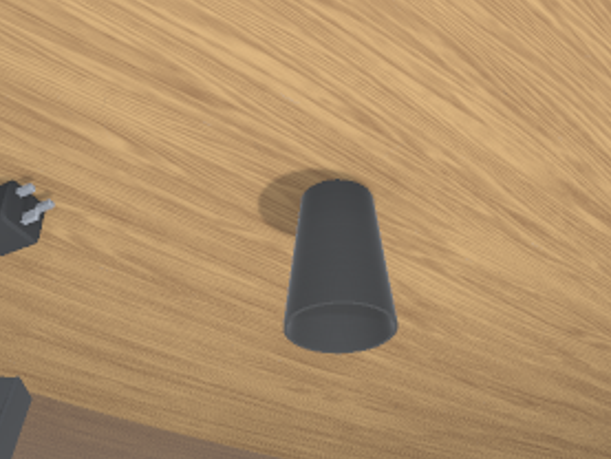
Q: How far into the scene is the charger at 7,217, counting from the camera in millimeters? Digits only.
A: 503
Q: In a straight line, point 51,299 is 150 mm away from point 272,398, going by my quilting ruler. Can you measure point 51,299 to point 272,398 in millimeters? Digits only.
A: 150
